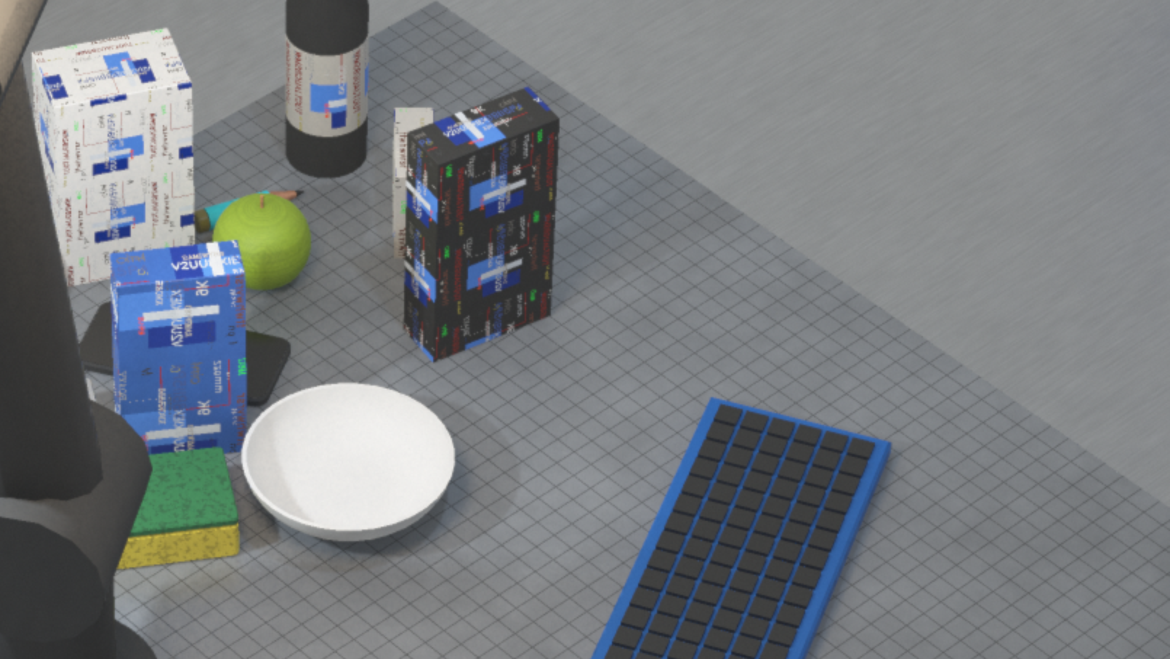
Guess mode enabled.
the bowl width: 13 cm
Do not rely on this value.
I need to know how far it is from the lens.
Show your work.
Actual size ~ 14.3 cm
Edge pixels: (243, 462), (454, 462)
Apparent size = 454 - 243 = 211 px
Focal length ~ 4920 px
Distance from the camera = focal length * actual size / apparent size = 4920 * 14.3 / 211 = 333.4 cm
